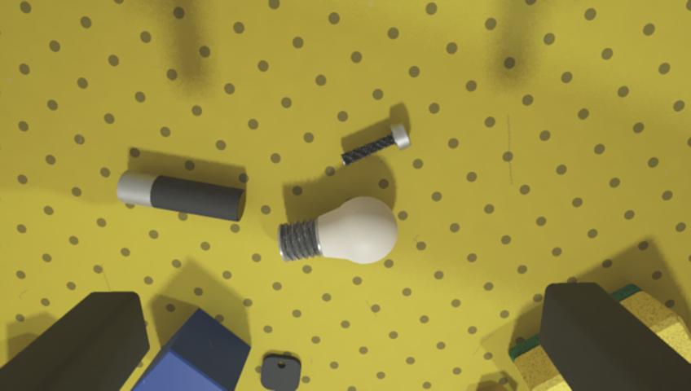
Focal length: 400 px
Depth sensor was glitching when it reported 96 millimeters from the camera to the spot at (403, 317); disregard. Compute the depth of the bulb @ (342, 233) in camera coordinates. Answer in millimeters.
Approximately 155 millimeters
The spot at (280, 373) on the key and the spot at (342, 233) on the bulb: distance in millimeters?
Approximately 91 millimeters
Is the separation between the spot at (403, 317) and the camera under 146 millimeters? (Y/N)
N
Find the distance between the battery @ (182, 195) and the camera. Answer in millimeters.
Approximately 163 millimeters
